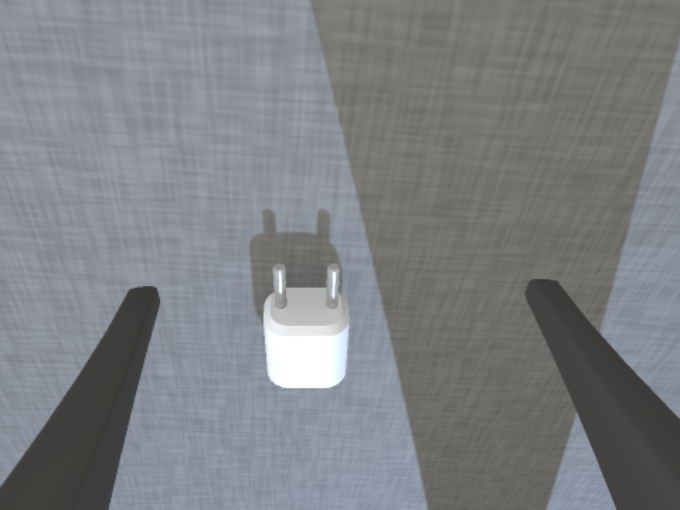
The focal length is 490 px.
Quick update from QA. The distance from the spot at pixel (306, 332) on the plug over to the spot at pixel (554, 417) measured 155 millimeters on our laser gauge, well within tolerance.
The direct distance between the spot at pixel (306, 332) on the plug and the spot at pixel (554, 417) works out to 155 millimeters.
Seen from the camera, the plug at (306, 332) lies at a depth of 174 millimeters.
